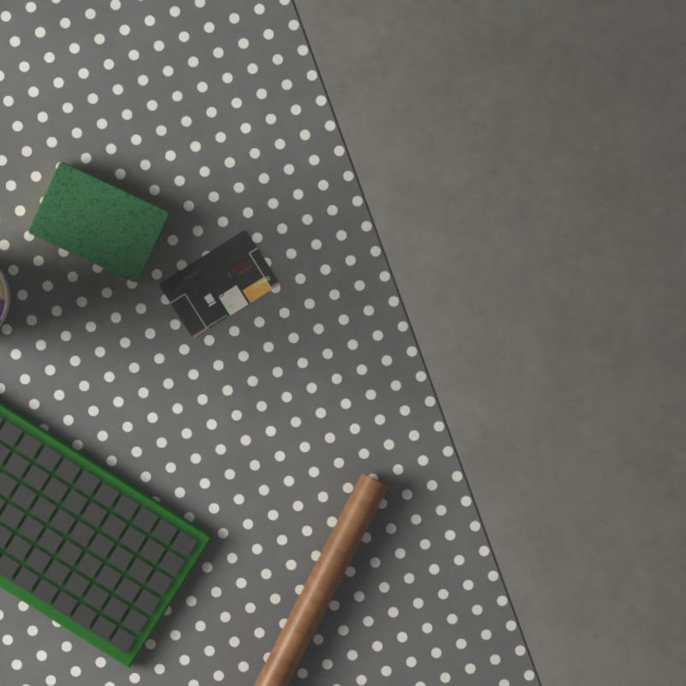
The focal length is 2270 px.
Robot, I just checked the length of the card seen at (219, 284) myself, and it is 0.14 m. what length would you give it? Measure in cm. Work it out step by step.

Real size = 14.0 cm (your figure)
Answer: 14.0 cm
